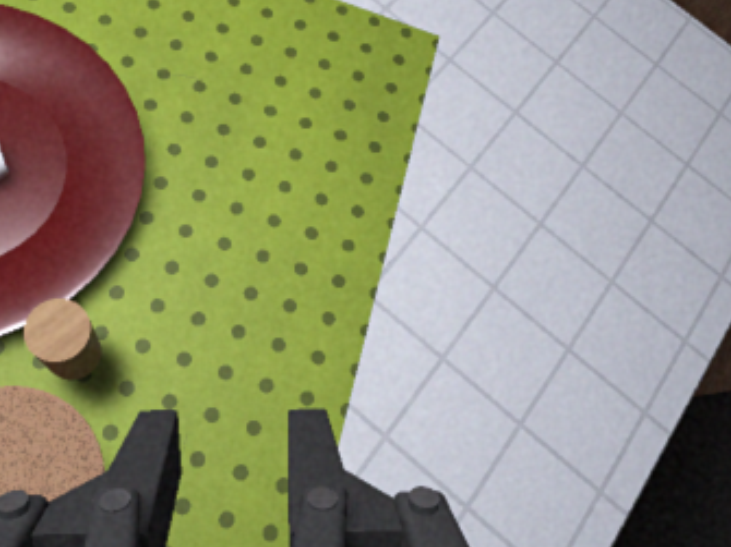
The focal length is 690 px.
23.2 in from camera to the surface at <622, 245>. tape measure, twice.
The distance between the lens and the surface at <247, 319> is 19.1 in.
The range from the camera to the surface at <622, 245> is 23.2 in.
